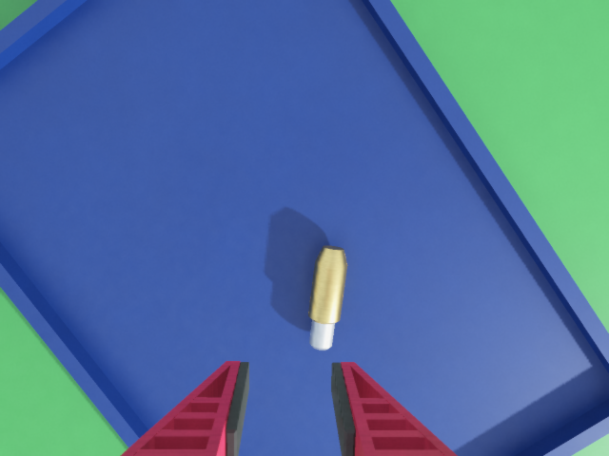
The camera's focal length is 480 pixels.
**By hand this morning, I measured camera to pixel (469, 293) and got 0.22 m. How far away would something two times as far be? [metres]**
That would be 0.44 m.

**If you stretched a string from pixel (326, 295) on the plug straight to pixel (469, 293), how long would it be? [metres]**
It comes to 0.067 m.

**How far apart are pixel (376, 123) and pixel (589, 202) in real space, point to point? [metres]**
I get 0.102 m.

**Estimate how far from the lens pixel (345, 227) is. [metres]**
The camera is 0.218 m from pixel (345, 227).

